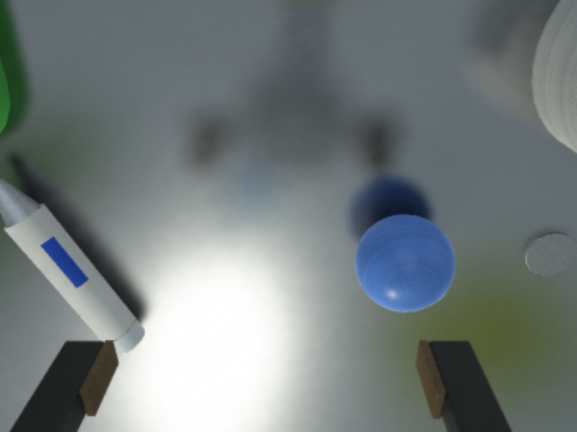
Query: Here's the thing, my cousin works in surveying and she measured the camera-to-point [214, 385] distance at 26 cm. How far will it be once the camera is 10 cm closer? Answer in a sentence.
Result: That comes to 16 cm.
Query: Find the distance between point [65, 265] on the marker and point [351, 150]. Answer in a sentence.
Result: I get 13.5 cm.
